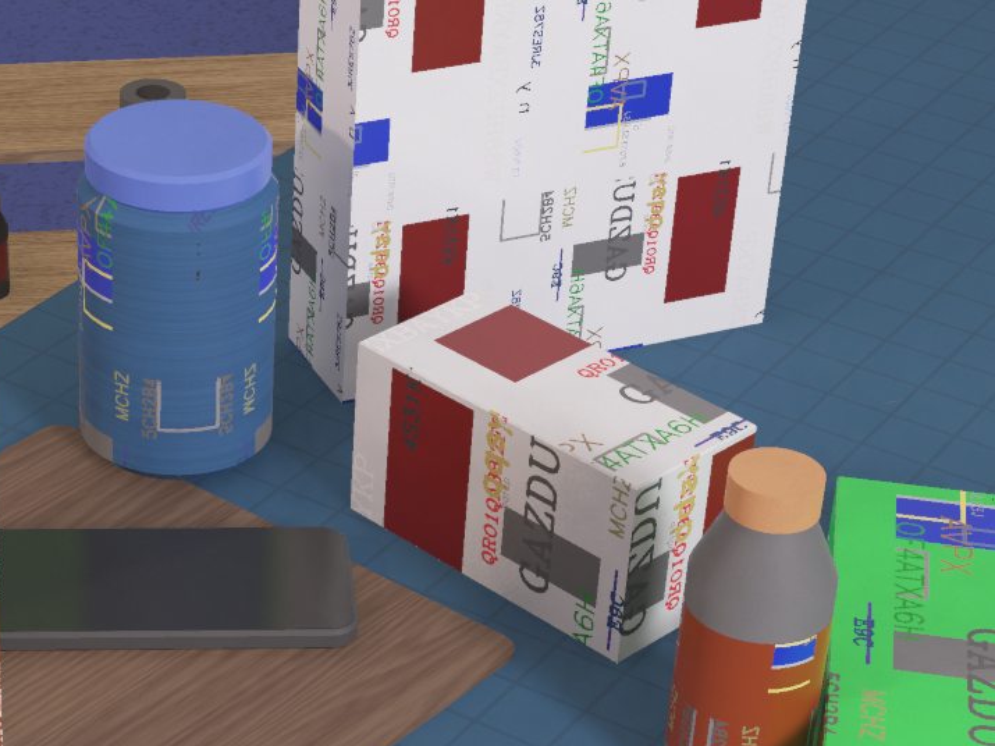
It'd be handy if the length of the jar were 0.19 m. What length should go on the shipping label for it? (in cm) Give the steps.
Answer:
Distance ≈ 109.2 cm
Opposite edges: (178, 100), (178, 479)
Size in pixels = 479 - 100 = 379 px
Focal length ≈ 2890 px
Actual size = distance × size in pixels / focal length = 109.2 × 379 / 2890 = 14.3 cm
